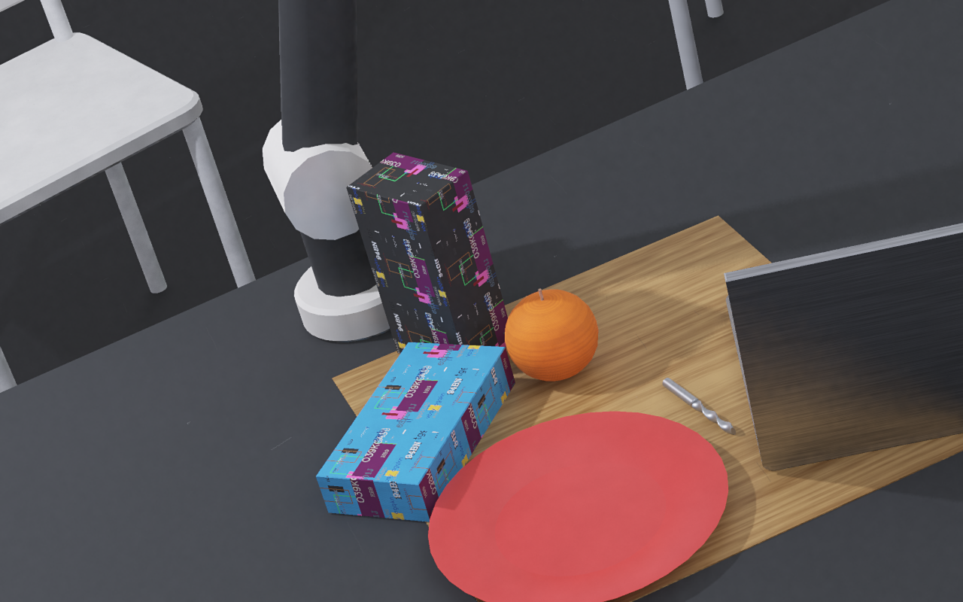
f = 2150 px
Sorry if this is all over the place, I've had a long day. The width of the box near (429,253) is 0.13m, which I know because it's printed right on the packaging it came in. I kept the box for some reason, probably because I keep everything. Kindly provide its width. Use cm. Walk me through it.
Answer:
Real span ≈ 13.0 cm (your figure)
No estimate is needed, so the answer is 13.0 cm.
